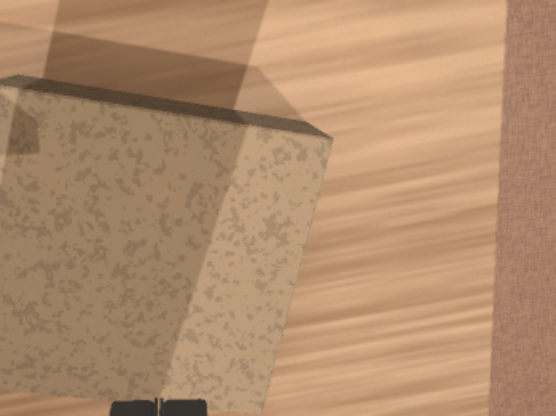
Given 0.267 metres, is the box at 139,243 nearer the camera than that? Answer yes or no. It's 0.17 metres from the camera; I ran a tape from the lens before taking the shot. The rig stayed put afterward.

yes

